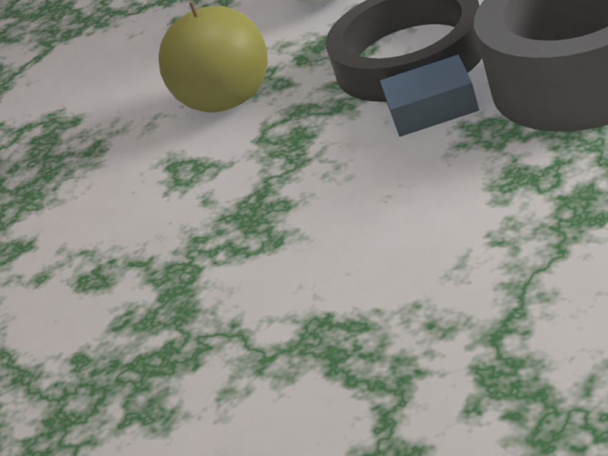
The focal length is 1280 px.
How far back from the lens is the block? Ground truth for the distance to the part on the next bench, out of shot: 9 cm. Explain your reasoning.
True size ≈ 4.9 cm
Edge pixels: (389, 109), (470, 81)
Size in the image = √((470 − 389)² + (109 − 81)²) = 86 px
Depth = focal length × true size / size in the image = 1280 × 4.9 / 86 = 72.9 cm
